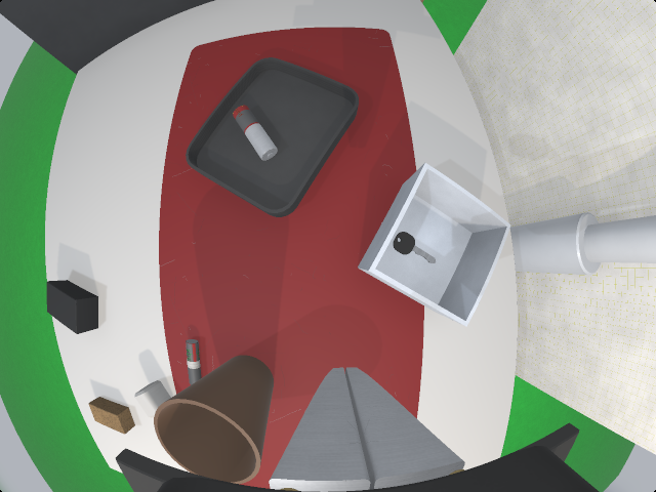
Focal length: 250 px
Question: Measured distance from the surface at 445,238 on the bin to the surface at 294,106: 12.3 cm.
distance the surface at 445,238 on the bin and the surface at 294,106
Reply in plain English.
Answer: Straight-line distance, the surface at 445,238 on the bin to the surface at 294,106: 12.3 cm.

